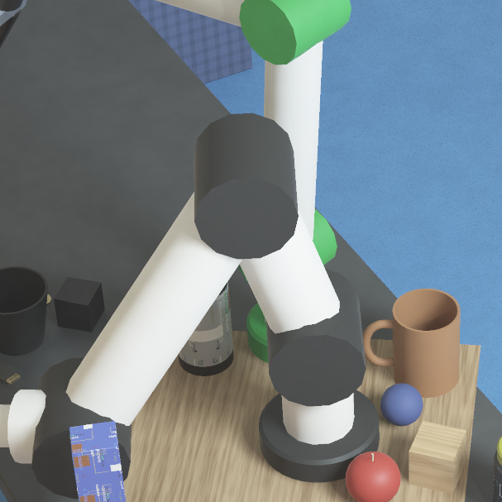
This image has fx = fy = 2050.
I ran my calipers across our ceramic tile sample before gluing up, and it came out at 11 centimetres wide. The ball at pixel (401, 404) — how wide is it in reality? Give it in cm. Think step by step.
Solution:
Depth ≈ 231.3 cm
Edge pixels: (380, 404), (422, 404)
Span in pixels = 422 - 380 = 42 px
True span = depth * span in pixels / focal length = 231.3 * 42 / 2050 = 4.7 cm
